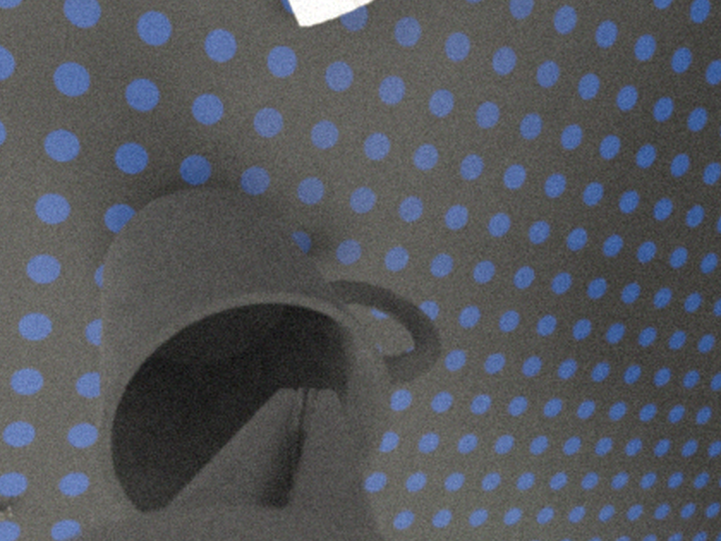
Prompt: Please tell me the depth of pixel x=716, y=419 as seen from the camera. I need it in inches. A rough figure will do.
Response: 17 in

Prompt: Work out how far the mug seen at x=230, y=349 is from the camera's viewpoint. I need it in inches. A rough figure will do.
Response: 11 in

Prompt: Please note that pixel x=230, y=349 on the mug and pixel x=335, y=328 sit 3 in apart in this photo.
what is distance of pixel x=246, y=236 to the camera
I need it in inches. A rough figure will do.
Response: 8 in

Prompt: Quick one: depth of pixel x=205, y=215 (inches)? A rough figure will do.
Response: 9 in

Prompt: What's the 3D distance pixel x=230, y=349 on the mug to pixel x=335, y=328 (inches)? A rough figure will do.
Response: 3 in

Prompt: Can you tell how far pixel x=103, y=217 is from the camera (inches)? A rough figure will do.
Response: 10 in

